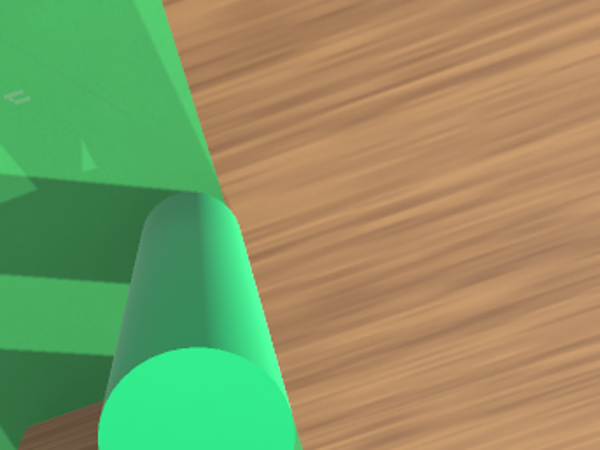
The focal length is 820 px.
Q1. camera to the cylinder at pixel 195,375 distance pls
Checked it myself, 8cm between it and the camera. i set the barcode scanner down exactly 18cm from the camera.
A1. 8cm

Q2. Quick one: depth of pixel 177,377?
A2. About 8cm

